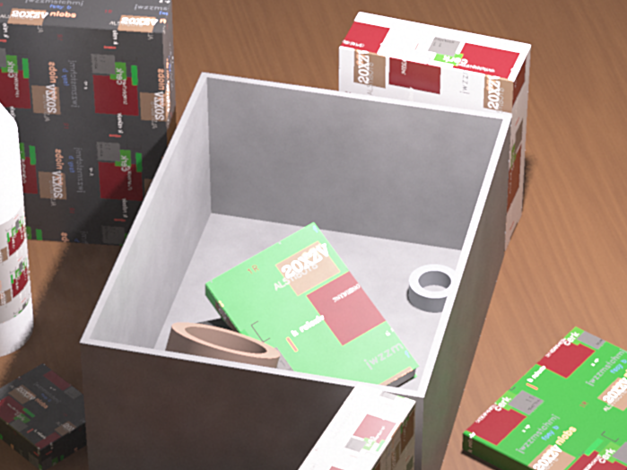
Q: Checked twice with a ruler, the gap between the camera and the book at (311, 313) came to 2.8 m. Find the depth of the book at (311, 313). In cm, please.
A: 280 cm.
